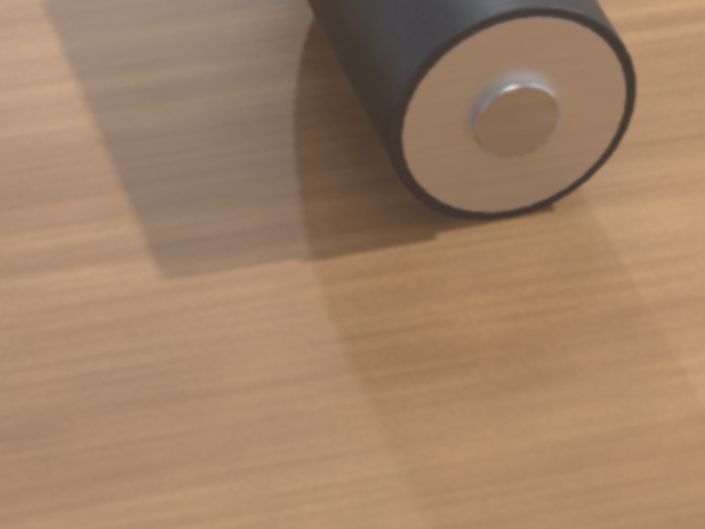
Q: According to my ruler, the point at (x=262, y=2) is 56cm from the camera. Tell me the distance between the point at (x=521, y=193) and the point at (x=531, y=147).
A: Straight line: 0.8cm.
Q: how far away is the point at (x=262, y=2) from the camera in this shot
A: It's 56cm away.
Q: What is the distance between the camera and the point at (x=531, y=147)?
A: The camera is 51.4cm from the point at (x=531, y=147).
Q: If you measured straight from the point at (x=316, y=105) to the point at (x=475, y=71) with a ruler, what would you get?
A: 4.1cm
